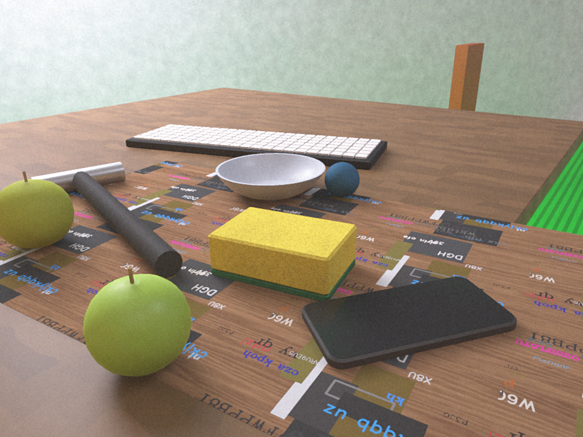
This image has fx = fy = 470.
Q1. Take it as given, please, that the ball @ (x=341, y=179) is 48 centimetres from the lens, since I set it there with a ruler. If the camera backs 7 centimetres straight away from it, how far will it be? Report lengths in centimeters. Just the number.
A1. 55

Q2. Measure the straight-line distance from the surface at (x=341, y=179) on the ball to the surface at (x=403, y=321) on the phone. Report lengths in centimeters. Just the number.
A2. 22.2

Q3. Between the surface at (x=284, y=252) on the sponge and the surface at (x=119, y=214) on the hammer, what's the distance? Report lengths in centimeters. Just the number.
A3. 17.7

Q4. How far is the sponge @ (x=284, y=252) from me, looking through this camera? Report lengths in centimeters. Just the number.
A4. 31.5

